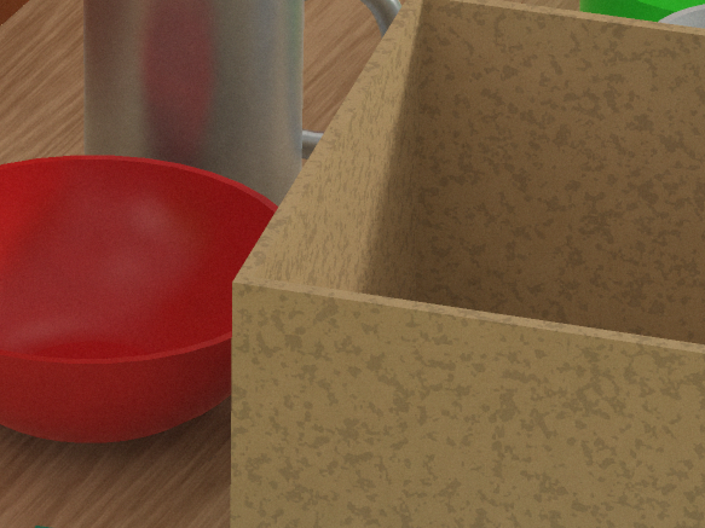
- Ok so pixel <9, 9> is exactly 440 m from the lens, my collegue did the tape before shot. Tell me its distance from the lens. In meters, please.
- Roughly 2.2 m. The 440 m figure must have the wrong number or unit.
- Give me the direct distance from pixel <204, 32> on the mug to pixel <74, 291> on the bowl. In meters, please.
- 0.09 m
